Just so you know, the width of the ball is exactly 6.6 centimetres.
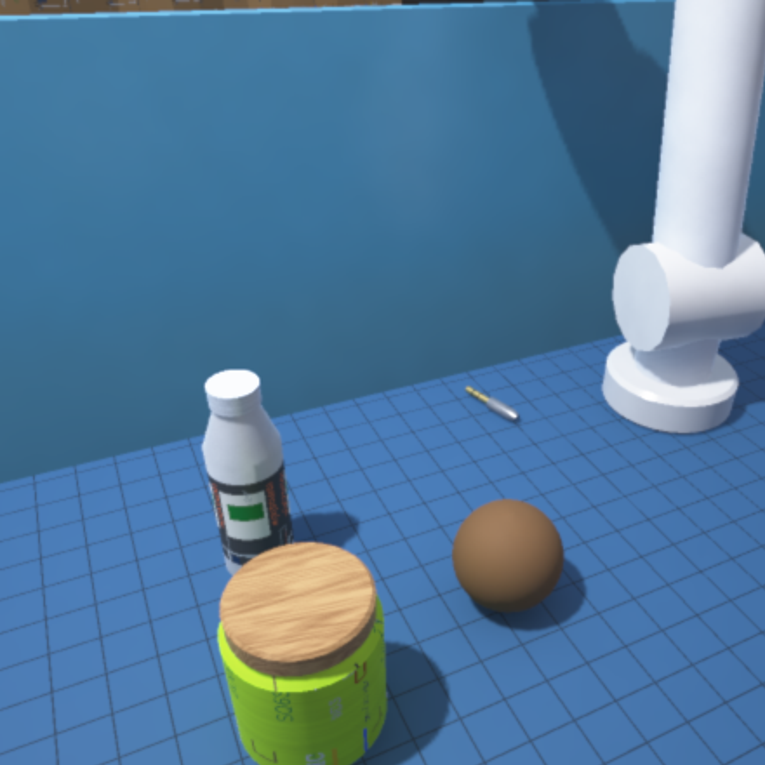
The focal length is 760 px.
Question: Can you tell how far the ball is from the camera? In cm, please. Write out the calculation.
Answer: True span ≈ 6.6 cm (your figure)
Edge pixels: (452, 555), (562, 555)
Span in the image = 562 - 452 = 110 px
Distance from the camera = focal length · true span / span in the image = 760 · 6.6 / 110 = 45.6 cm
